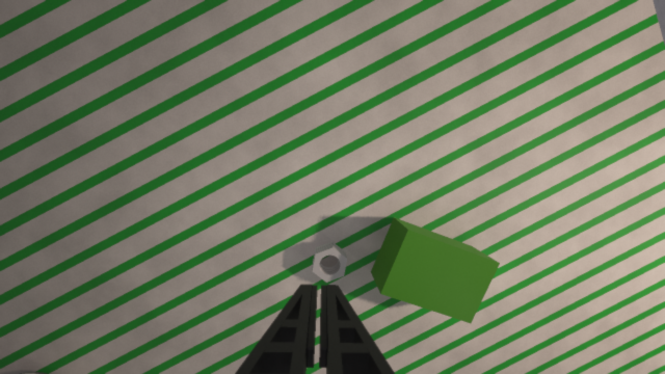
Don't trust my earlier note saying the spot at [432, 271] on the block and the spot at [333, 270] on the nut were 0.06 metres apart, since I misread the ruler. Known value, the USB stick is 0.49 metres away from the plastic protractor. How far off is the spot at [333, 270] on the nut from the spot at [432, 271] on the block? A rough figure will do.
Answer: 0.08 metres
